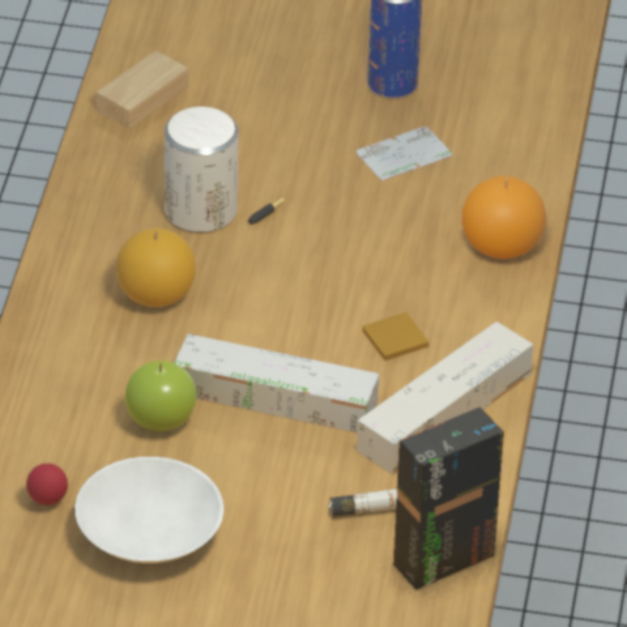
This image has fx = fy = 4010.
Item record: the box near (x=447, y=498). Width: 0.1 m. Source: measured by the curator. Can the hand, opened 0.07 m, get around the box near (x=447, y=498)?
No.
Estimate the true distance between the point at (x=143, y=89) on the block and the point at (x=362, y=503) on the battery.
0.66 m.
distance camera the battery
3.83 m.
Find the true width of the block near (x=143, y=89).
0.05 m.
